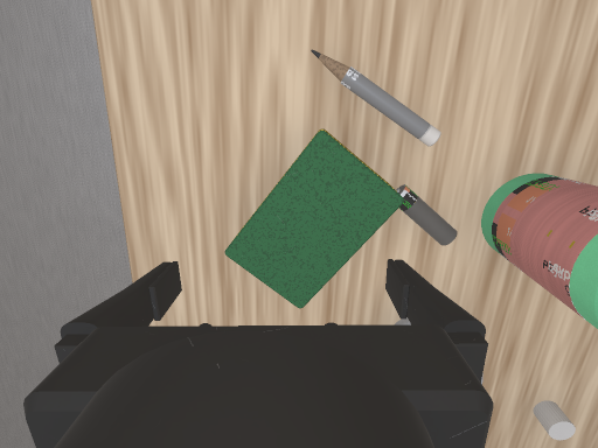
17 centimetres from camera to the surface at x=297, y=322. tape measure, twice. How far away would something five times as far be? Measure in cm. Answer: Going by the figure you gave, it's 85 centimetres.
